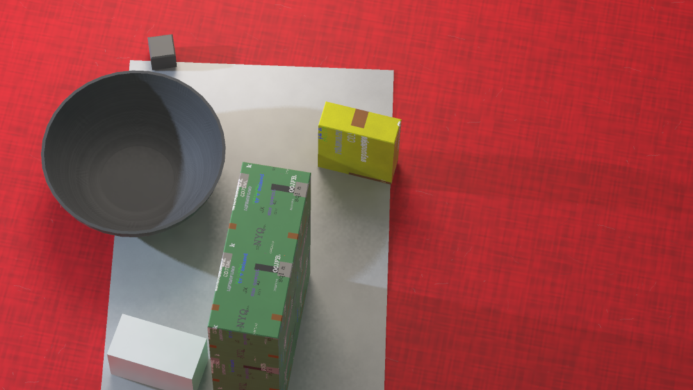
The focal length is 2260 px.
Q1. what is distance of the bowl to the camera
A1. 2.23m

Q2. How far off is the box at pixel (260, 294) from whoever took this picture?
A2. 1.93m

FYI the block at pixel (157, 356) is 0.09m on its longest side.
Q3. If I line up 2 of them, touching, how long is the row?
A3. 0.18m

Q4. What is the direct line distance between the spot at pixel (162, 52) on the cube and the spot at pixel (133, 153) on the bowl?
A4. 0.11m

